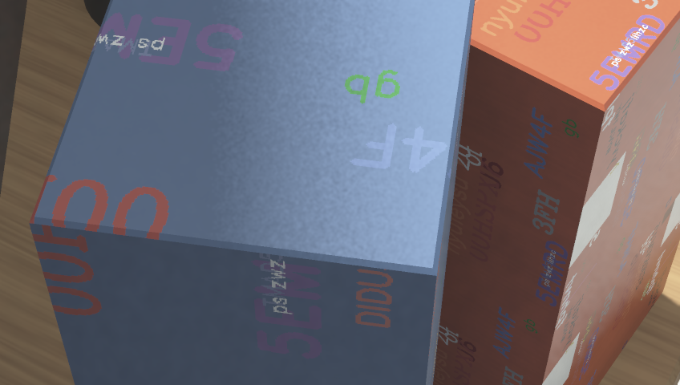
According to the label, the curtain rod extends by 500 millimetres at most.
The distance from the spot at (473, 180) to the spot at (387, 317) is 80 millimetres.
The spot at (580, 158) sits 280 millimetres from the camera.
